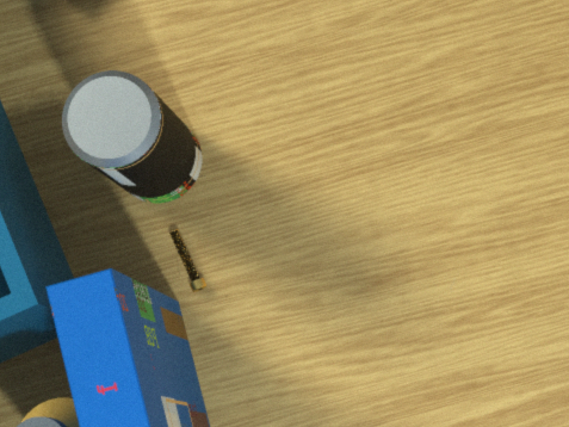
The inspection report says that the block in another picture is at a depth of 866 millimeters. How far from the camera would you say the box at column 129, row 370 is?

The camera sees the box at column 129, row 370 at a depth of 859 millimeters.

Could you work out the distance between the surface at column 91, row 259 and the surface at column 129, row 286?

The 3D distance between the surface at column 91, row 259 and the surface at column 129, row 286 comes to 156 millimeters.

